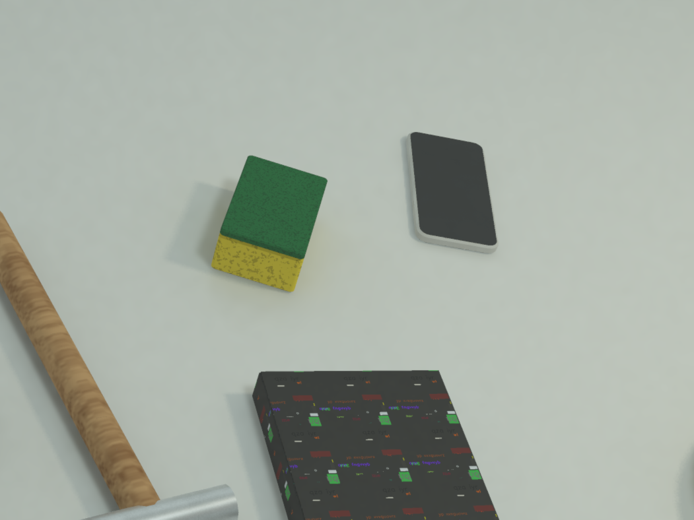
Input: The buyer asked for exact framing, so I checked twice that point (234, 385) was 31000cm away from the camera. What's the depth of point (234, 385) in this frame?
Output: I think there's been a mix-up: it looks like 116.2cm, not 31000cm.
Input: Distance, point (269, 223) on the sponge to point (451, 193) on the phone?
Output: 20.5cm
